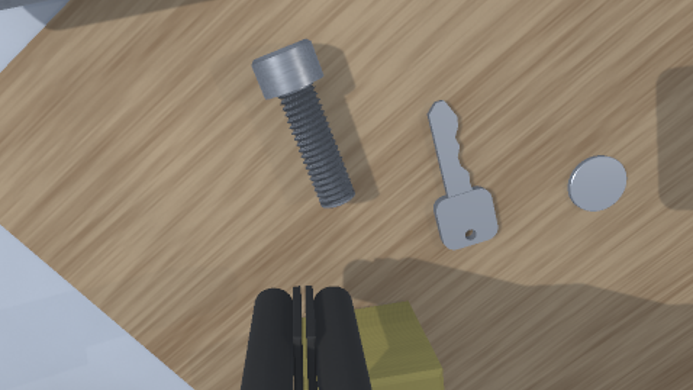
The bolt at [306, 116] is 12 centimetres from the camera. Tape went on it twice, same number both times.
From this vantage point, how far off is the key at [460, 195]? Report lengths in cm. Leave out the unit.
14.2
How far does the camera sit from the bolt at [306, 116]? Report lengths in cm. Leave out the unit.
12
